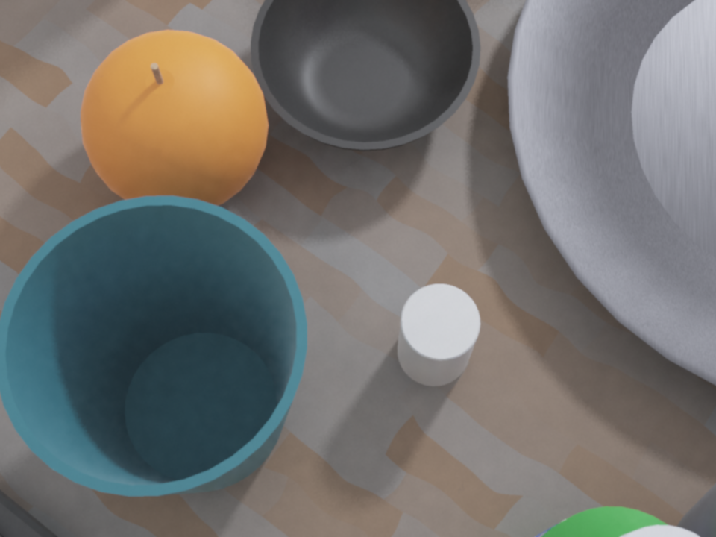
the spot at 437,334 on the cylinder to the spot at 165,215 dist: 100 mm.
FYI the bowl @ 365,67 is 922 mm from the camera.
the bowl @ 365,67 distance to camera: 922 mm.
